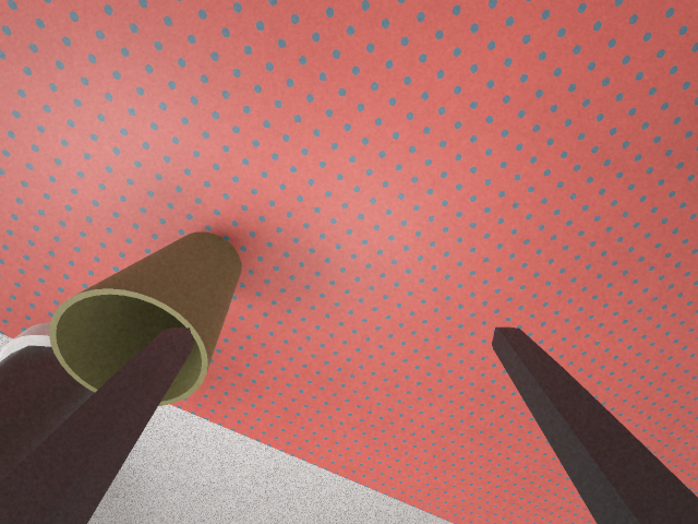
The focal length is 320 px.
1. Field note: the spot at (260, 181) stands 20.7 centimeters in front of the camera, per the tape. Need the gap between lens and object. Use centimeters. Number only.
20.7
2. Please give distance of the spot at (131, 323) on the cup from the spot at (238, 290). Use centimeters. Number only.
7.1
